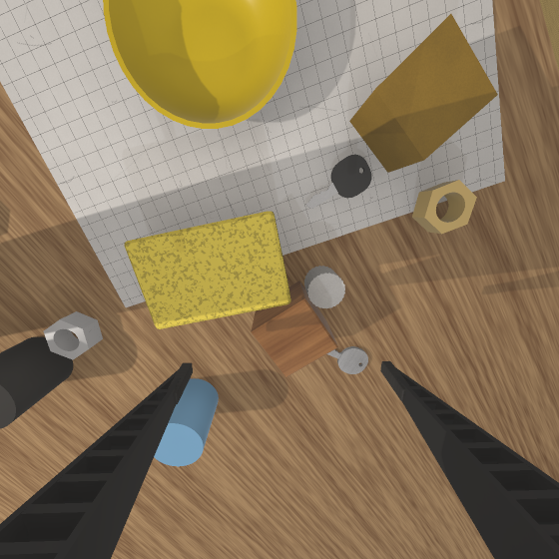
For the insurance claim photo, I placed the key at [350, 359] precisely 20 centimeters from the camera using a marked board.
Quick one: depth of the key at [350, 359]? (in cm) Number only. 20
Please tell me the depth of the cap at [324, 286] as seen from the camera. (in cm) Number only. 16.2
